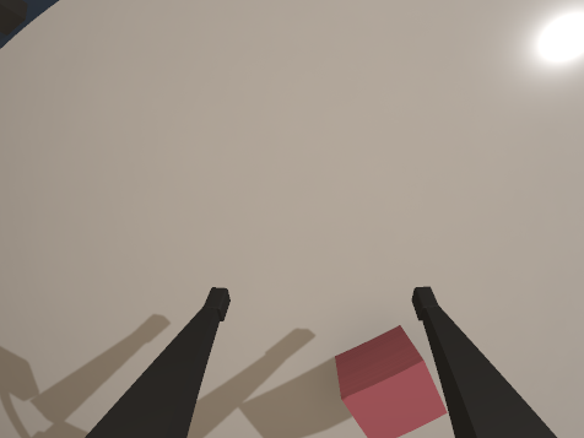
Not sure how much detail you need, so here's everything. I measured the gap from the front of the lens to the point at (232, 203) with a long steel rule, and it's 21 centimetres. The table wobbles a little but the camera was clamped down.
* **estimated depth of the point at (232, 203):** 21 centimetres
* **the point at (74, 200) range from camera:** 22 centimetres
